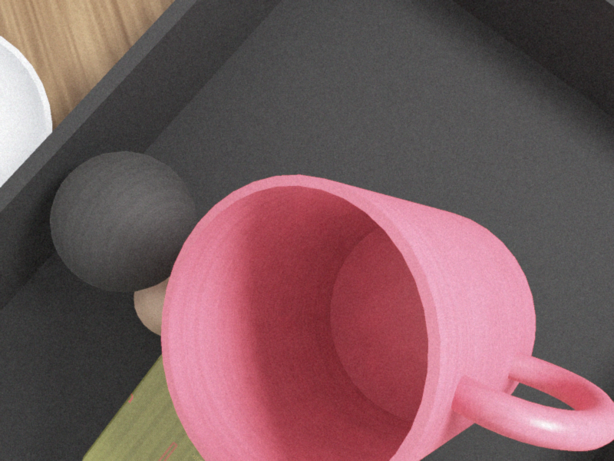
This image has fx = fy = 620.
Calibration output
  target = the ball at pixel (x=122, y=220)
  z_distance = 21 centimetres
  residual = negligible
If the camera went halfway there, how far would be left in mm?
105 millimeters
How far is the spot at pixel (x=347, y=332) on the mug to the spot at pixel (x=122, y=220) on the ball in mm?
90 millimeters
